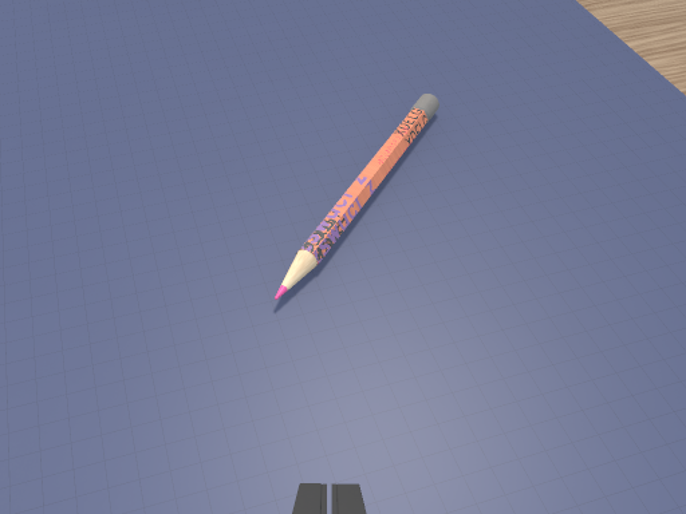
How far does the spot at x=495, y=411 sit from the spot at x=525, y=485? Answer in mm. approx. 25 millimeters
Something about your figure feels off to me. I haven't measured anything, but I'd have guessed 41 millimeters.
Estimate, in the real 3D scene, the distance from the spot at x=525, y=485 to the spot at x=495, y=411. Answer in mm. approx. 25 millimeters
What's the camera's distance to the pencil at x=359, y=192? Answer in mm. approx. 284 millimeters
